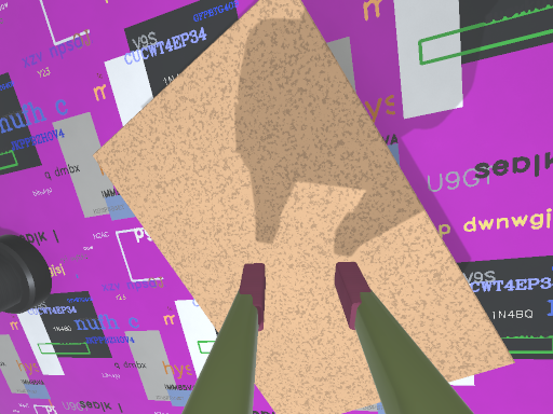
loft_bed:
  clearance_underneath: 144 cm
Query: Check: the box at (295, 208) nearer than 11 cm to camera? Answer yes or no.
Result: No.
